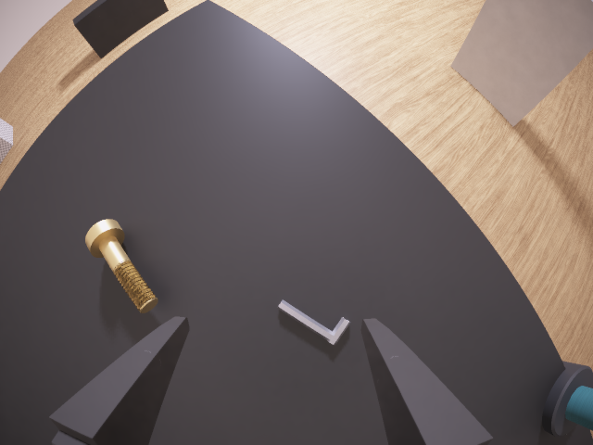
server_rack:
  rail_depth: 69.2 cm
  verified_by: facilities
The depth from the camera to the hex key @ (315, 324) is 19.4 cm.
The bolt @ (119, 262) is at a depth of 19.2 cm.
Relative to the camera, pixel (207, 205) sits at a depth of 22.7 cm.
